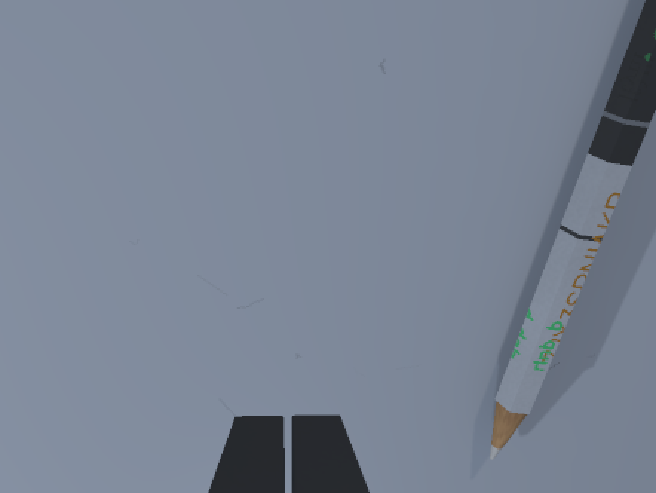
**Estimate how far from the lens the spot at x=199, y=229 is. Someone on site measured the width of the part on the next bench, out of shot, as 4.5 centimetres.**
13.9 centimetres

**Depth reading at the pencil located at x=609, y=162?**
12.9 centimetres

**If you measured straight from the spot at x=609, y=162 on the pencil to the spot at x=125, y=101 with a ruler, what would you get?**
8.9 centimetres

